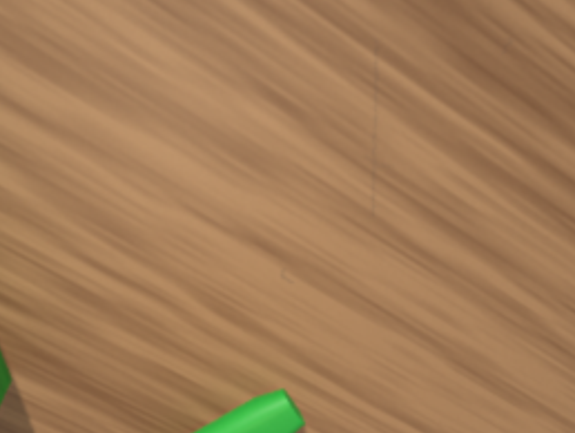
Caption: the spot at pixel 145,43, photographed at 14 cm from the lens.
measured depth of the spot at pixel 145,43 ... 14 cm
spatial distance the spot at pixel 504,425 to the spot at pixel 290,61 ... 11.6 cm
